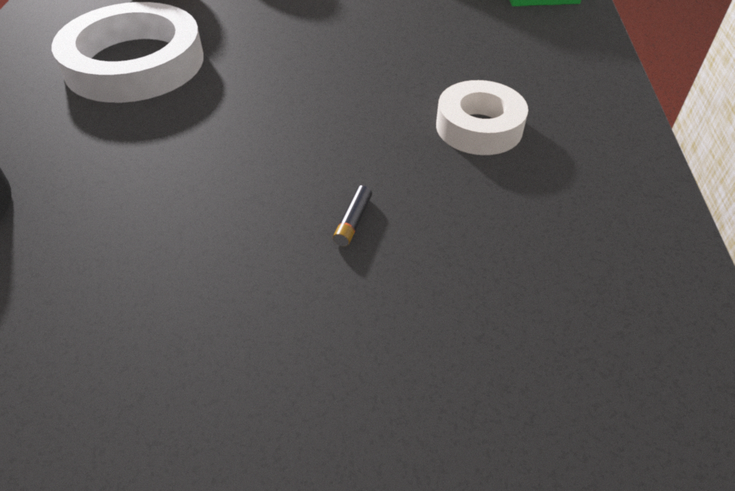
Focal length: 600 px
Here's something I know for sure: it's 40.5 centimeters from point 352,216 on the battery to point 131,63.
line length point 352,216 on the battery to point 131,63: 40.5 centimeters
